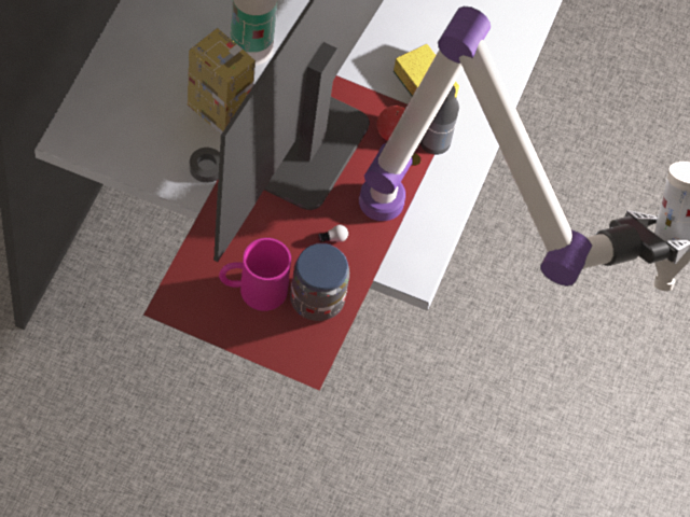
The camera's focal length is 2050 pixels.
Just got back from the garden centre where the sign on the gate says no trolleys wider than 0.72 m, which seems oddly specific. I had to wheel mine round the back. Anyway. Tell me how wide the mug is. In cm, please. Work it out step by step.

Distance: about 331.0 cm
Endpoints: (241, 296), (287, 250)
Span in pixels = sqrt((287 - 241)^2 + (296 - 250)^2) = 65 px
True span = distance * span in pixels / focal length = 331.0 * 65 / 2050 = 10.5 cm
